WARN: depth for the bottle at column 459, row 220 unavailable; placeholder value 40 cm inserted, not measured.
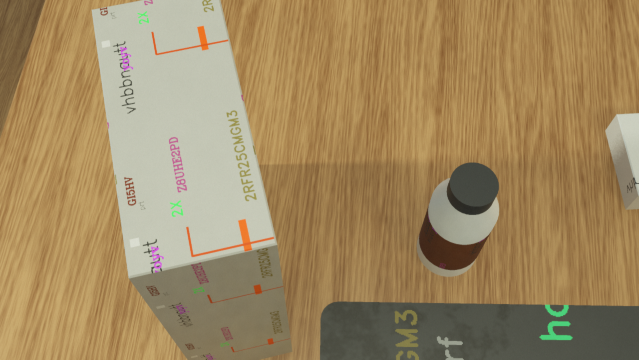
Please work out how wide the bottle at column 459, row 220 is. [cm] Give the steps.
Depth ≈ 48.4 cm
Edges: (429, 204), (489, 234)
Size in the image = √((489 - 429)² + (234 - 204)²) = 67 px
Focal length ≈ 750 px
Physical size = depth · size in the image / focal length = 48.4 · 67 / 750 = 4.3 cm
